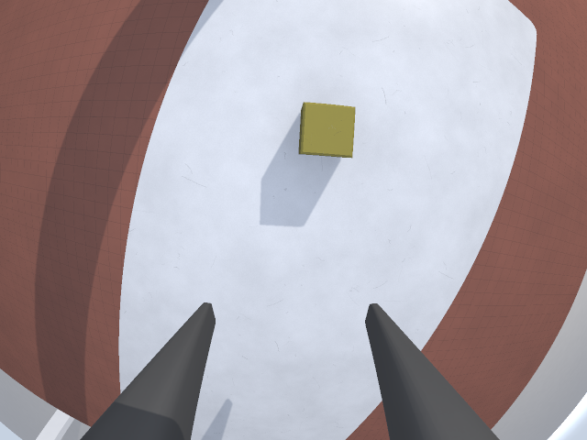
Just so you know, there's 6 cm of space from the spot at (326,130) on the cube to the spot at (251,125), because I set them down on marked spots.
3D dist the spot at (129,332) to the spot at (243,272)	15 cm
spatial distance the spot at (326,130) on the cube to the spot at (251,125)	6 cm
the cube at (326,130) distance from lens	16 cm
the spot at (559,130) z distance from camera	19 cm
